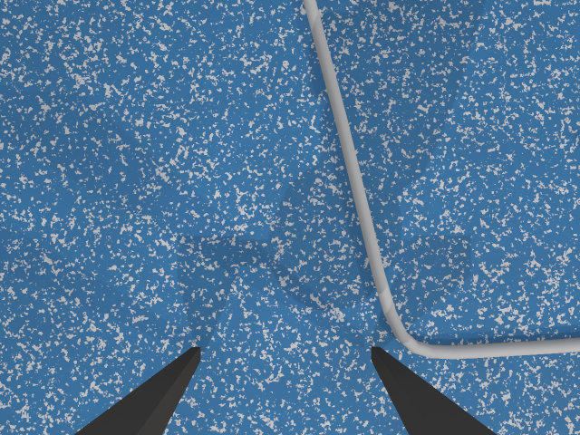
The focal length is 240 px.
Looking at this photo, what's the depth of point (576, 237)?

About 136 mm from the camera.

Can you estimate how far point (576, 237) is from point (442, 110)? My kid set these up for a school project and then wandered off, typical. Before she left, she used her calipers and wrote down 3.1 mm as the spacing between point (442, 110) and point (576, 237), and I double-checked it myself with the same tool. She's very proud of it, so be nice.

About 104 mm, going by the photo. Is 3.1 mm a typo?

